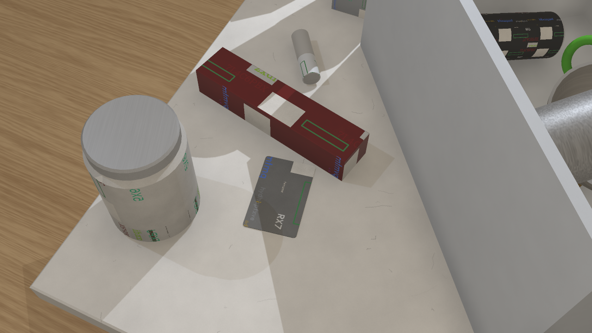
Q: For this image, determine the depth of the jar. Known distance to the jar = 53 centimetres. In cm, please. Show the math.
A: Distance from the camera = 53.0 cm, as given
There's nothing to calculate: the depth is 53.0 cm.
